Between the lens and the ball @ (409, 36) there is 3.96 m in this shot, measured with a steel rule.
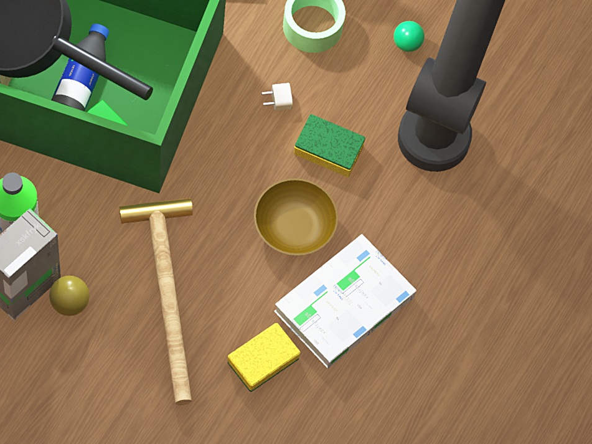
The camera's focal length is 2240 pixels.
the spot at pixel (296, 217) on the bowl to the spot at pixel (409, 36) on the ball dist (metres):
0.39
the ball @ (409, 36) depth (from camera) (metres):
3.96
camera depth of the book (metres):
3.77
